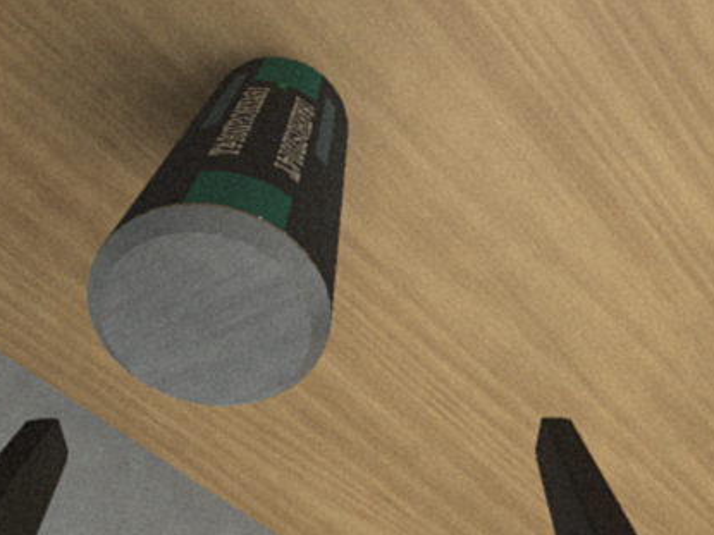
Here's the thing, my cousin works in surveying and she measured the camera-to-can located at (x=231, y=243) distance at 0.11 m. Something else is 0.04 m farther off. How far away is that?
It works out to 0.15 m.
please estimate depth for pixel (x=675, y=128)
0.213 m.
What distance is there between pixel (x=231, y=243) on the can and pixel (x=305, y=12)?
Straight line: 0.113 m.
